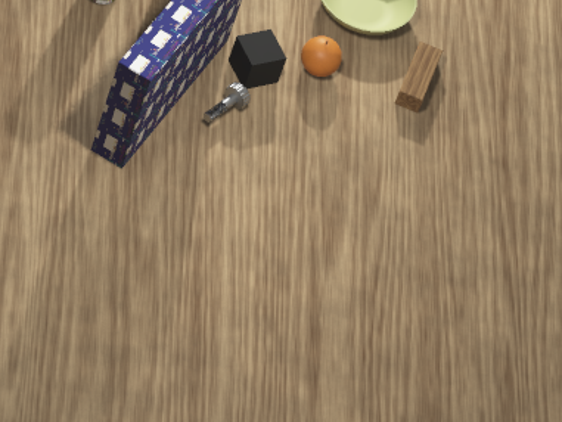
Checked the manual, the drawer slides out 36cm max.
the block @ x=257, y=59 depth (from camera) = 550cm
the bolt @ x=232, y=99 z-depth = 548cm
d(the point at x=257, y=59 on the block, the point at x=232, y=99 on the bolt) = 7cm
